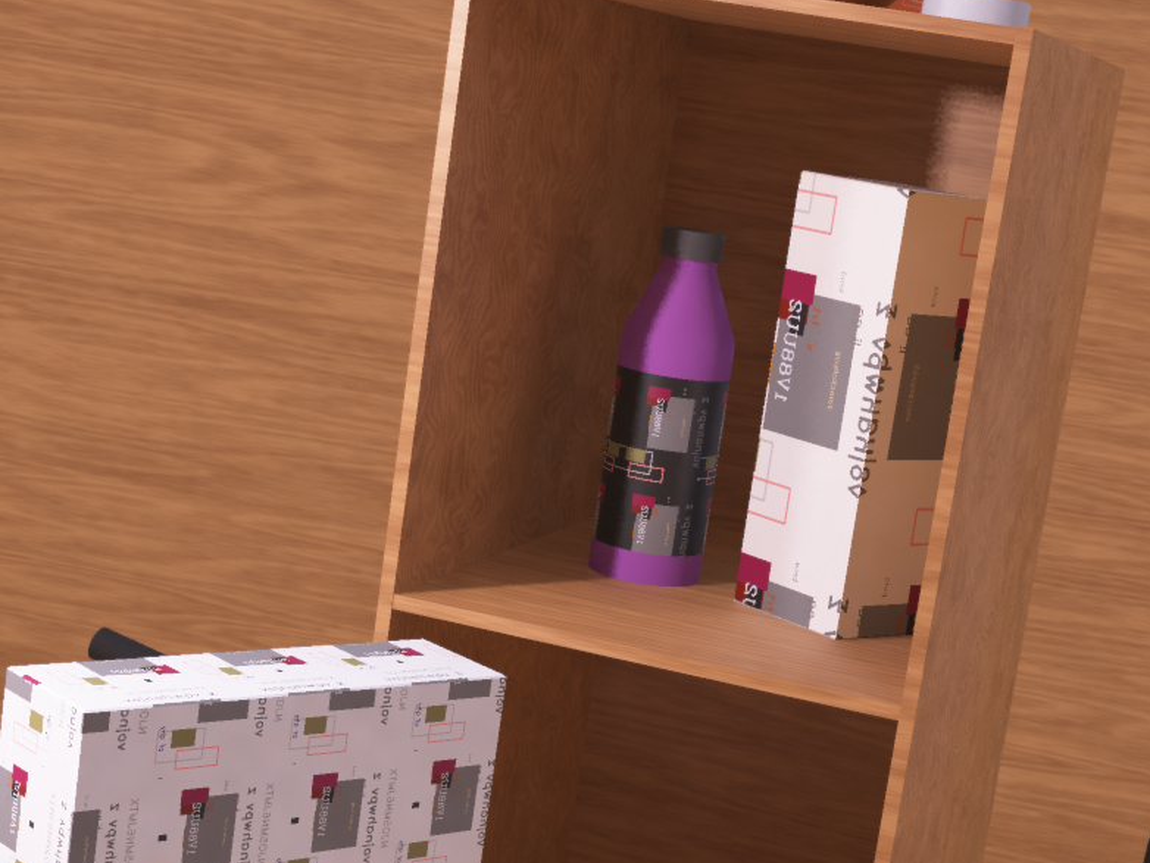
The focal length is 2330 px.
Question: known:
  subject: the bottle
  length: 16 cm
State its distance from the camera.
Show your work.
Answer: Actual span = 16.0 cm, as given
Edge pixels: (642, 582), (694, 229)
Span in pixels = √((694 − 642)² + (582 − 229)²) = 357 px
Depth = focal length × actual span / span in pixels = 2330 × 16.0 / 357 = 104.4 cm
